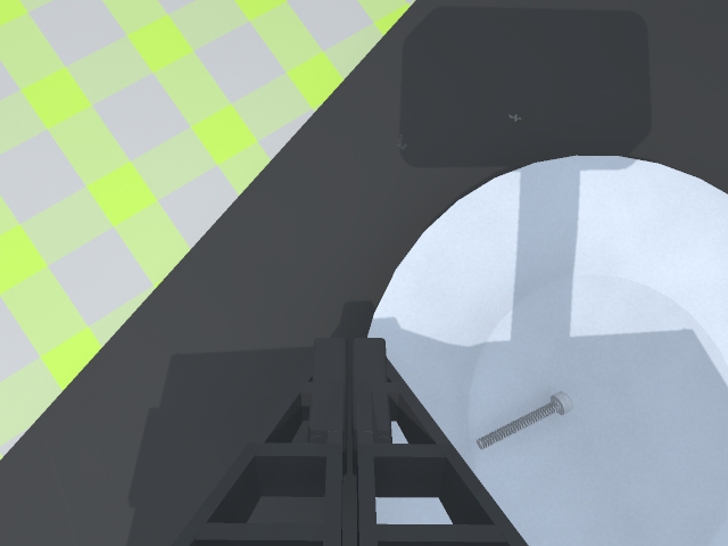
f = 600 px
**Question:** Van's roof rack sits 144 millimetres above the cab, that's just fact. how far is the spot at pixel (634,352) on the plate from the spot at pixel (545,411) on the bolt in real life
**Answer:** ~35 millimetres

